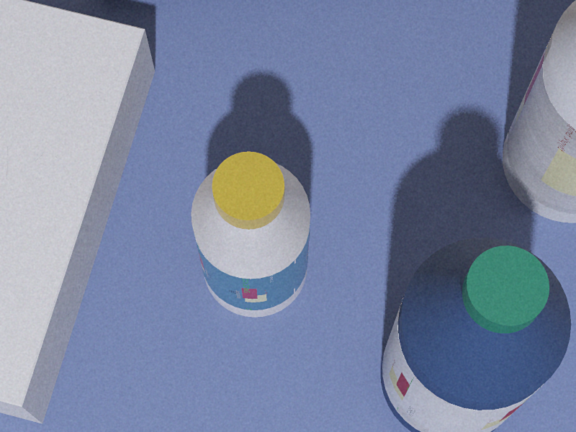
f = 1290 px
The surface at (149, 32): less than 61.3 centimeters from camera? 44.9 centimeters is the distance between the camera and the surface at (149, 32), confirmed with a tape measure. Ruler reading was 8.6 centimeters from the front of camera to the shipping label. Yes
